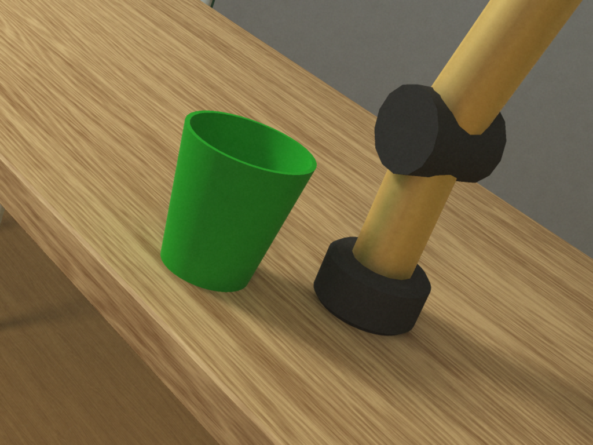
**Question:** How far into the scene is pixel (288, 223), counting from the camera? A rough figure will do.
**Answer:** About 73 cm from the camera.

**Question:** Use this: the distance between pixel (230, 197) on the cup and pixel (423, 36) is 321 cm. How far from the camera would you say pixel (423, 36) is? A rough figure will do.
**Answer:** Depth: 365 cm.

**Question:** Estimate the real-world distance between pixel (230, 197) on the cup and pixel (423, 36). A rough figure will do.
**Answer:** I'll go with the given 321 cm.

